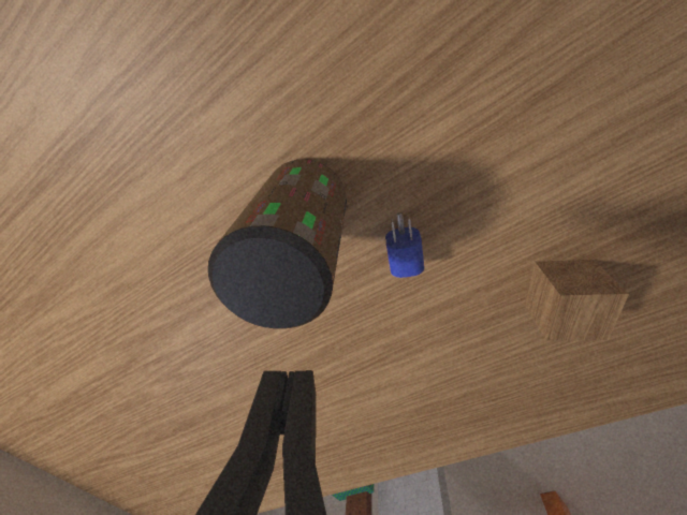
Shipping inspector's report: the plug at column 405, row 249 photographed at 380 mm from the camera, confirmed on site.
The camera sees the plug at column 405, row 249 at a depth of 380 mm.
